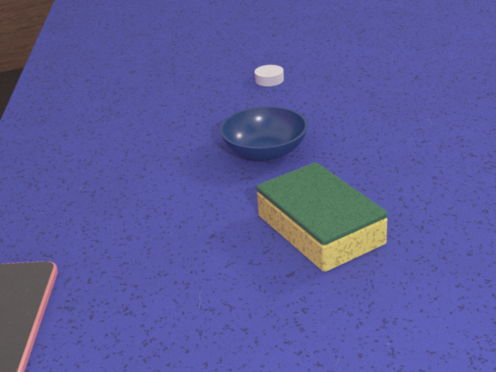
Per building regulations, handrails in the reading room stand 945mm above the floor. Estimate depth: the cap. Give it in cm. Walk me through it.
Real size ≈ 3.4 cm
Edge pixels: (254, 75), (283, 75)
Apparent size = 283 - 254 = 29 px
Focal length ≈ 760 px
Distance from the camera = focal length × real size / apparent size = 760 × 3.4 / 29 = 89.1 cm
